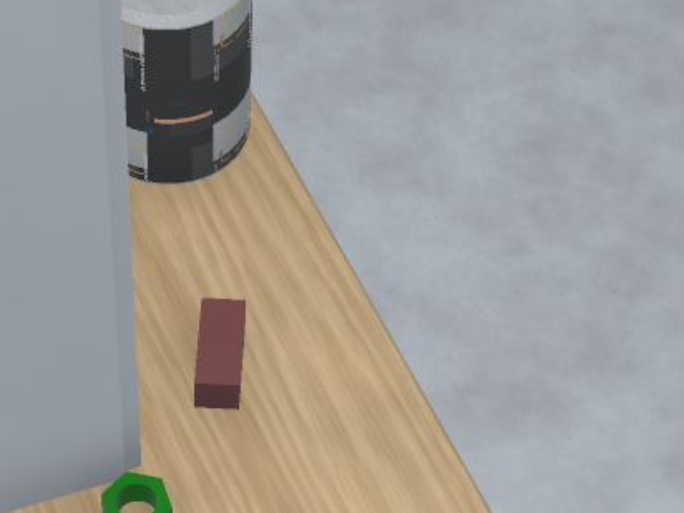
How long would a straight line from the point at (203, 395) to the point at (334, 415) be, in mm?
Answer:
Close to 56 millimetres.
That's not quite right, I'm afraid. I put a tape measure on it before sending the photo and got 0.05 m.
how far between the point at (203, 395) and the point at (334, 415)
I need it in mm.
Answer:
From what you told me, 50 millimetres.
